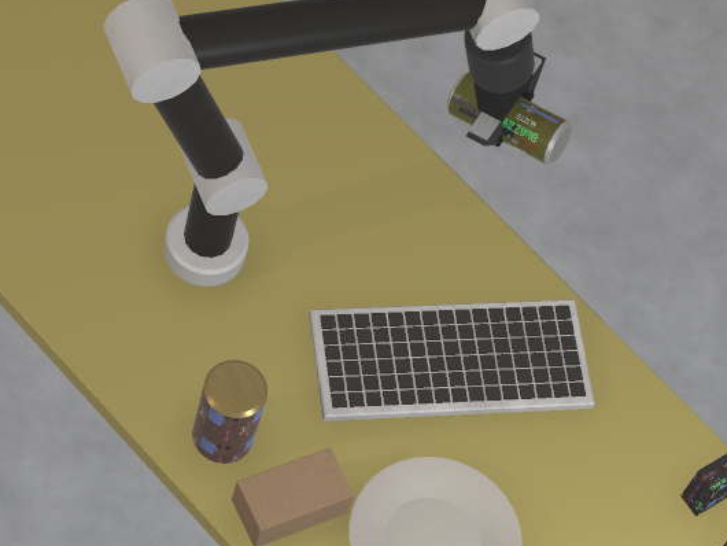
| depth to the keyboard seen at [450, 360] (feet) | 9 |
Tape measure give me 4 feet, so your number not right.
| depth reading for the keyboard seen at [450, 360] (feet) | 4 |
